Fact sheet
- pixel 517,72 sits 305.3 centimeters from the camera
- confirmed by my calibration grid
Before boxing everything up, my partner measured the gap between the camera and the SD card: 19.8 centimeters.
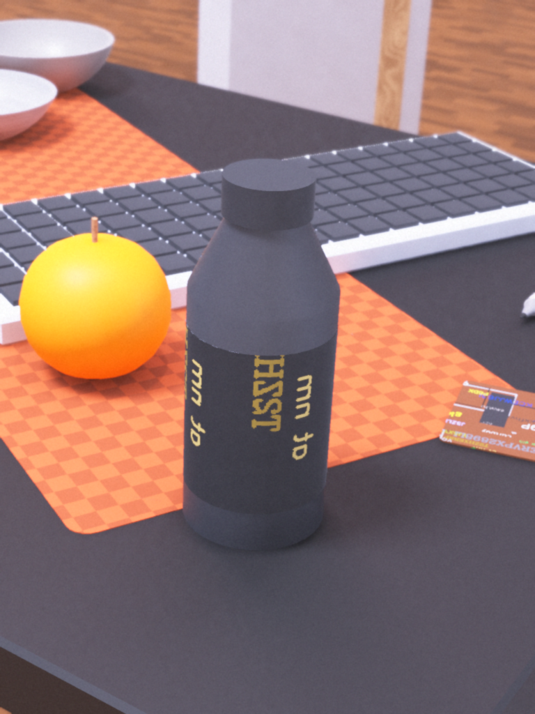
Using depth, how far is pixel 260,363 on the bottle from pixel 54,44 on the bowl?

49.7 centimeters

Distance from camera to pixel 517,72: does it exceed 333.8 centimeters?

no

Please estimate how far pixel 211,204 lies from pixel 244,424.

23.2 centimeters

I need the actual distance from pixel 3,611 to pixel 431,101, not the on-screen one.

258.6 centimeters

